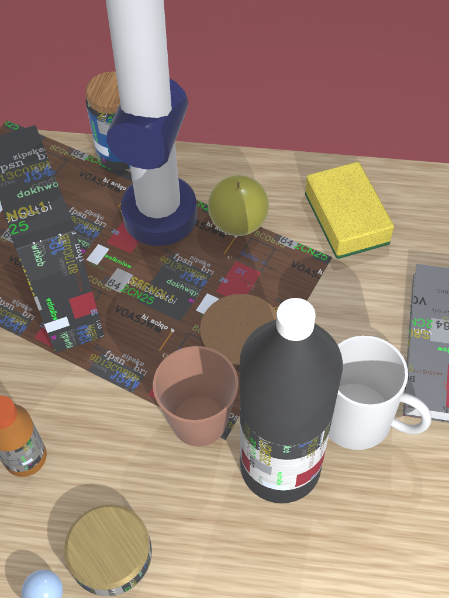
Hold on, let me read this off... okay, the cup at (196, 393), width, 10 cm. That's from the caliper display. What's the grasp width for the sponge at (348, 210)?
9.4 cm

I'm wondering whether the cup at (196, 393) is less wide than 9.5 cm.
No

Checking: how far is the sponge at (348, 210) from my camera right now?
123.5 cm

